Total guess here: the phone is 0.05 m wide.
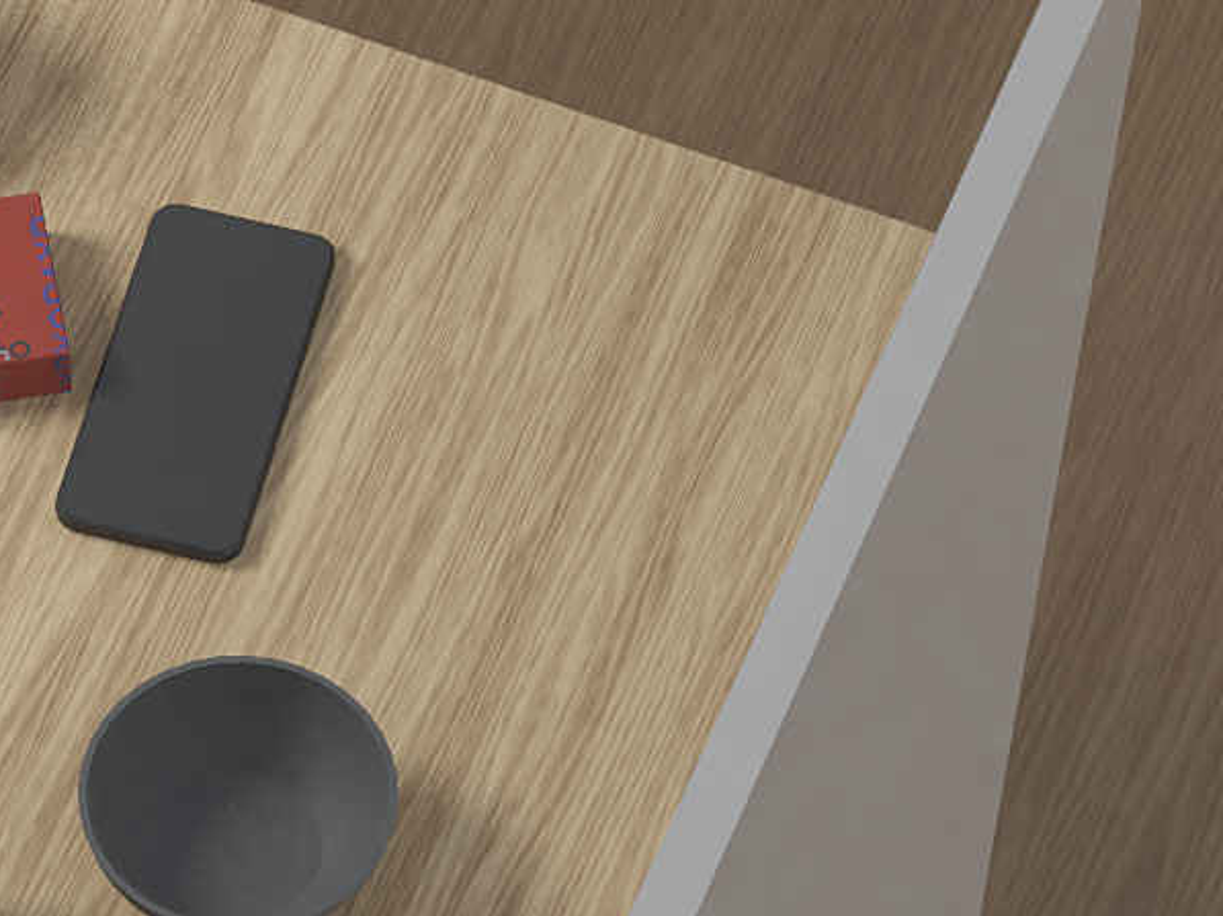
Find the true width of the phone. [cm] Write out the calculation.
Distance from the camera ~ 274.4 cm
Edges: (104, 353), (286, 412)
Span in pixels = sqrt((286 - 104)**2 + (412 - 353)**2) = 191 px
Focal length ~ 7230 px
Real span = distance from the camera * span in pixels / focal length = 274.4 * 191 / 7230 = 7.2 cm
